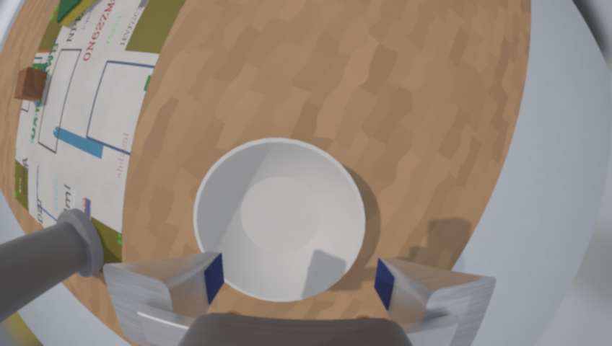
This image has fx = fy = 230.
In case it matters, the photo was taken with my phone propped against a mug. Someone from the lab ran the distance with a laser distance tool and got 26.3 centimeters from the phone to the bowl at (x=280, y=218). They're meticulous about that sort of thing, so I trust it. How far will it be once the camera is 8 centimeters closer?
18.3 centimeters.
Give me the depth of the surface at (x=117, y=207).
25.7 centimeters.
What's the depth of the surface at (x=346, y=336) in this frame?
5.5 centimeters.
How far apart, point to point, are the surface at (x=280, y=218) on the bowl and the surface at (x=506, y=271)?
271.5 centimeters.
